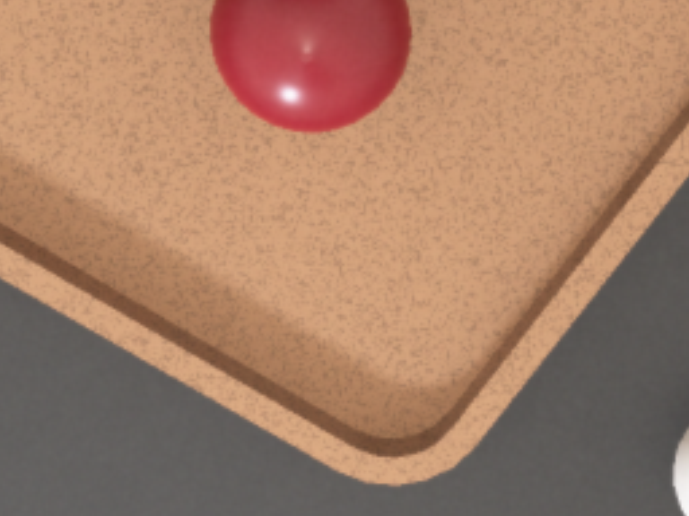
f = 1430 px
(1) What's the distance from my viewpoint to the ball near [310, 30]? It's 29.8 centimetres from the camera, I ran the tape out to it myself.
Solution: 29.8 centimetres
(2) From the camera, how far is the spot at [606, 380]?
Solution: about 38.1 centimetres
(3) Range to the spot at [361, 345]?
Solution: about 37.5 centimetres
